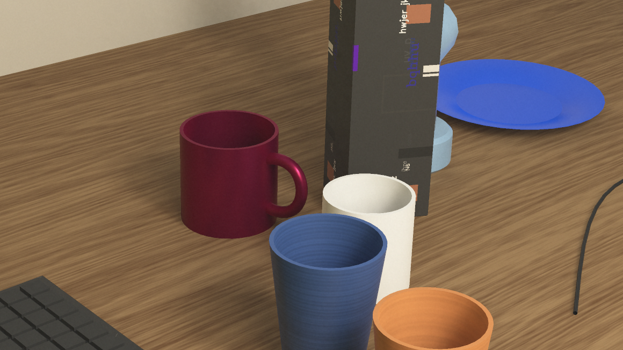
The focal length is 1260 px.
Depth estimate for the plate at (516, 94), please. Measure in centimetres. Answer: About 133.7 cm.
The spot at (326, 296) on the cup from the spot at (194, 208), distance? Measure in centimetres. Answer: About 25.8 cm.
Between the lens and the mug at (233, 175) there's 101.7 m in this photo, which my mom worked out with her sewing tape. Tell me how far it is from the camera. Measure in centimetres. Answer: It looks closer to 101.7 cm, so I'd double-check that 101.7 m.
